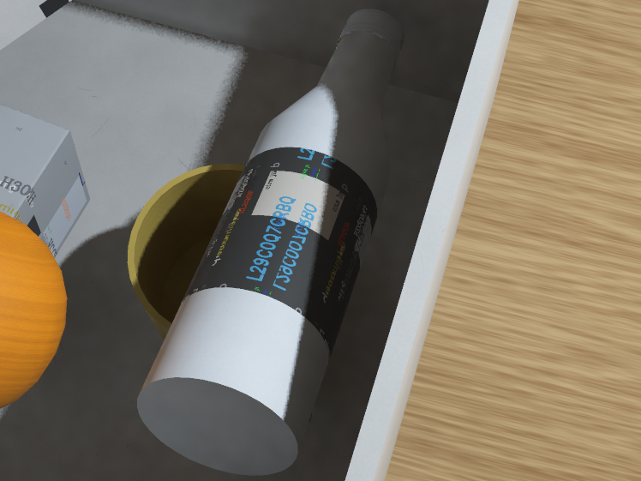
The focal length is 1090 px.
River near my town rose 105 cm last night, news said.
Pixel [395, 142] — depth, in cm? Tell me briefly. Close to 59.7 cm.
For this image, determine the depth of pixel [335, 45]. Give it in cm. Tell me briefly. Its depth is about 58.8 cm.
